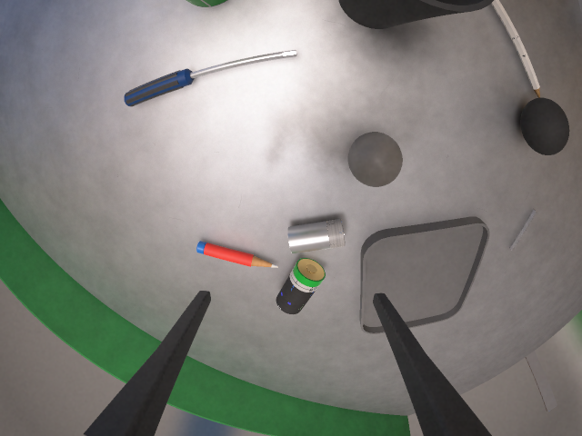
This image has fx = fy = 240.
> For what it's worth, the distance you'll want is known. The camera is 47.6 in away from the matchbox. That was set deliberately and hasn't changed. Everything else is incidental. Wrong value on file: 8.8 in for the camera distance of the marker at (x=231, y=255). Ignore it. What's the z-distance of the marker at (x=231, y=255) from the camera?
Around 9.7 in
